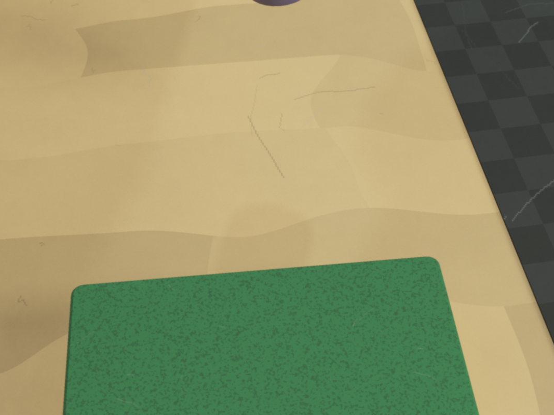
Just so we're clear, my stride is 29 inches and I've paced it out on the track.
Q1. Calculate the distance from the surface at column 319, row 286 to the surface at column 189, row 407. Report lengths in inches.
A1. 2.2 inches.

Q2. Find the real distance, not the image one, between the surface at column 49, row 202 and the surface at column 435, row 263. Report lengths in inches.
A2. 5.9 inches.

